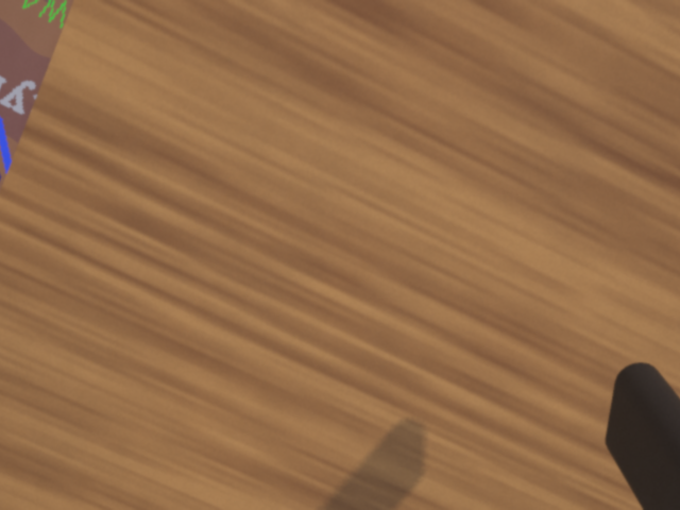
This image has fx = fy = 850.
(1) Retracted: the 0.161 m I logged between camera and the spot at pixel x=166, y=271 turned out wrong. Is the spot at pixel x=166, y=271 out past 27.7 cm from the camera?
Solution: no
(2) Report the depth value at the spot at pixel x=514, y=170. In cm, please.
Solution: Roughly 18.5 cm.
